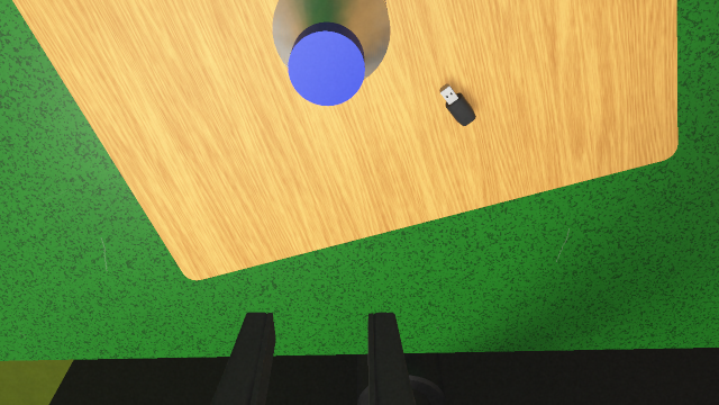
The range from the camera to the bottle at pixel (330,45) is 8.3 inches.
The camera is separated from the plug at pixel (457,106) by 15.6 inches.
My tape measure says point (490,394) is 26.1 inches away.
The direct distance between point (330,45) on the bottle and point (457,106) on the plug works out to 7.5 inches.
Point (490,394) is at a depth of 26.1 inches.
